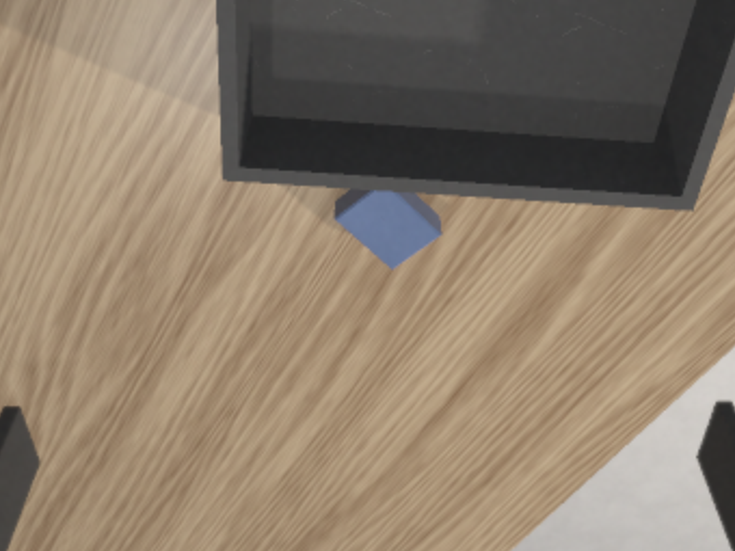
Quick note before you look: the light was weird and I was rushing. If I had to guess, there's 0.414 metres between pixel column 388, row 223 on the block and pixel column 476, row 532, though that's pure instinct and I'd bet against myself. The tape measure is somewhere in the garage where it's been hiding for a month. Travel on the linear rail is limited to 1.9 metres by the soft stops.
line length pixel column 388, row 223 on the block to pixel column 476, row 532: 0.306 metres
